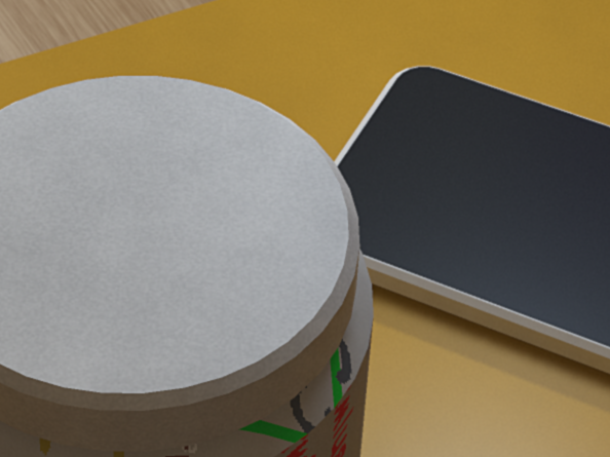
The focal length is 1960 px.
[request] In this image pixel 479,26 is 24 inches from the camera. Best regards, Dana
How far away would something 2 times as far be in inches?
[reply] 48 inches.
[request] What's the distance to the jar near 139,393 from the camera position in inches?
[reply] ~14 inches.
